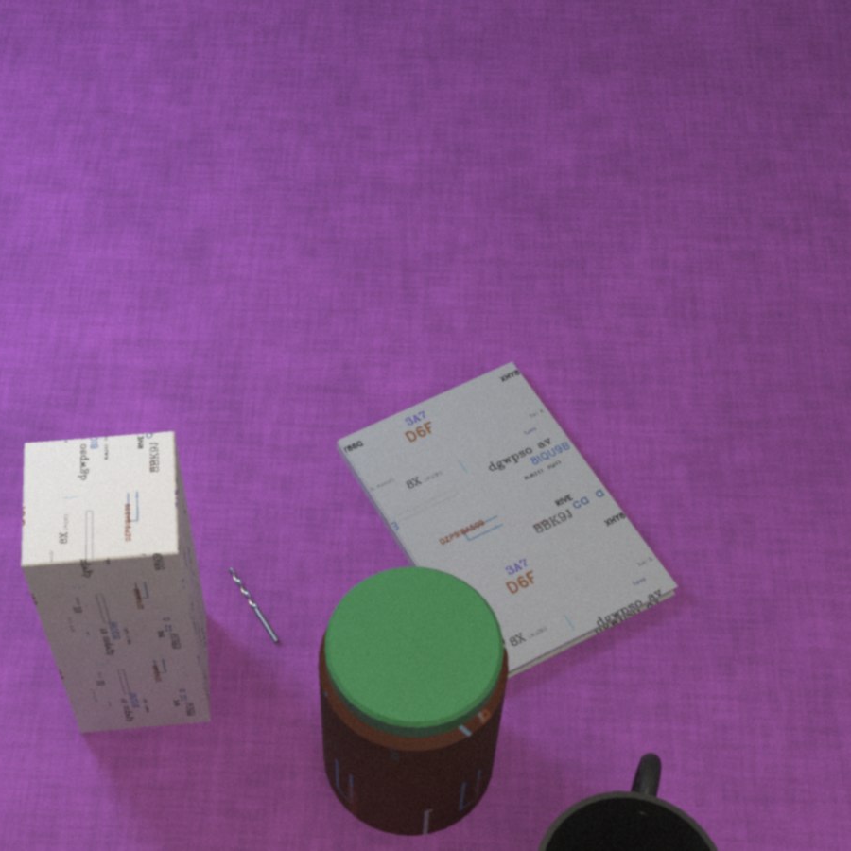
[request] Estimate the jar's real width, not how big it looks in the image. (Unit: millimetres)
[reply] 85 mm
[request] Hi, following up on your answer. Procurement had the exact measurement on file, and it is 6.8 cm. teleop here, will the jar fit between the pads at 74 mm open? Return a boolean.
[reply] true
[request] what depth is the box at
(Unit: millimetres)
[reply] 601 mm
